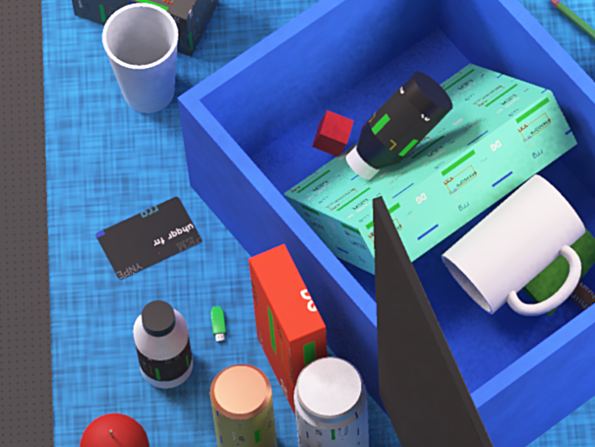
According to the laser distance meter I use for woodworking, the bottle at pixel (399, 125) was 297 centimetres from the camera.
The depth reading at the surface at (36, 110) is 401 centimetres.
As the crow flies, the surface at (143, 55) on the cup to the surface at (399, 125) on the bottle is 32 centimetres.
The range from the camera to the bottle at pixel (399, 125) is 297 centimetres.
